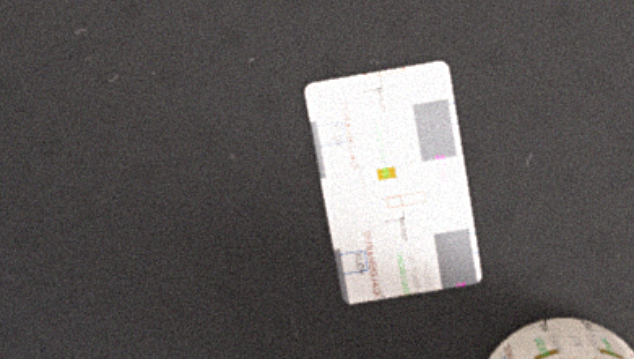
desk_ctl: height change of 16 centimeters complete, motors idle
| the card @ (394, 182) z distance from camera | 42.3 centimeters |
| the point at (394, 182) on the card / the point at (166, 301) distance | 10 centimeters |
